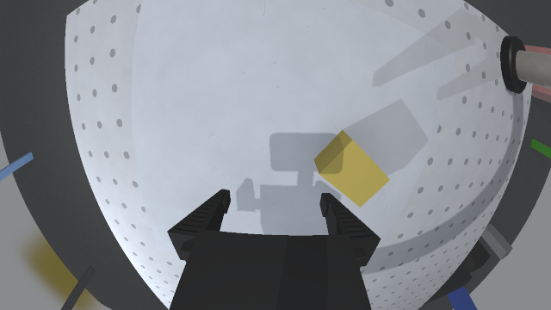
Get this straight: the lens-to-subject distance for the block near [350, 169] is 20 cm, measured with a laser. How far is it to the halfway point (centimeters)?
10 cm
